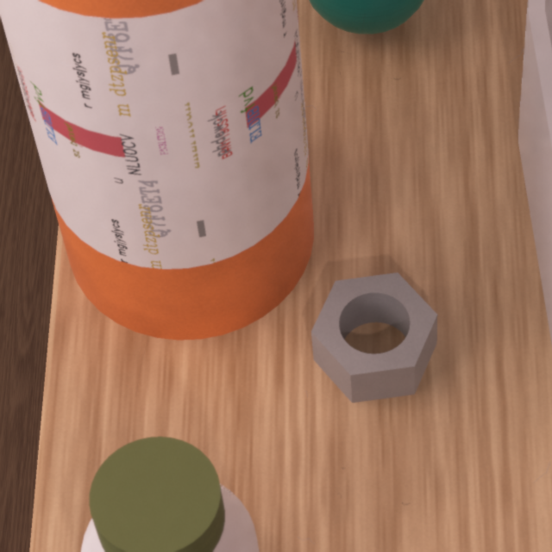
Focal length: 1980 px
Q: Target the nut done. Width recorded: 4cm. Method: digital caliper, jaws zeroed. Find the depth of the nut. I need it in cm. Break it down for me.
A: True span = 4.0 cm (as stated)
Endpoints: (312, 346), (436, 329)
Apparent span = √((436 - 312)² + (346 - 329)²) = 125 px
Depth = focal length · true span / apparent span = 1980 · 4.0 / 125 = 63.4 cm
